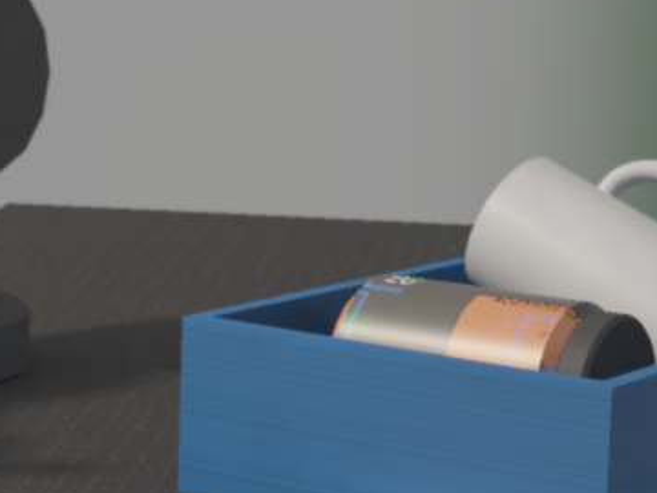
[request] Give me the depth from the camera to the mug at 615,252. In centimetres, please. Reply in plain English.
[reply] In camera coordinates, the mug at 615,252 has a depth of 109.6 centimetres.
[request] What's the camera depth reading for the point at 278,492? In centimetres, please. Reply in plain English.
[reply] The camera depth at the point at 278,492 is 102.9 centimetres.
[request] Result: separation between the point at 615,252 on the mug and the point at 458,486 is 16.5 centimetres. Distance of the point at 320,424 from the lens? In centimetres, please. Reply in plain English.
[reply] Relative to the camera, the point at 320,424 sits at a depth of 101.6 centimetres.
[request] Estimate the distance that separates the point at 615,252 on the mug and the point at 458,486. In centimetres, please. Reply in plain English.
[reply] The segment joining the point at 615,252 on the mug and the point at 458,486 has a length of 16.5 centimetres.
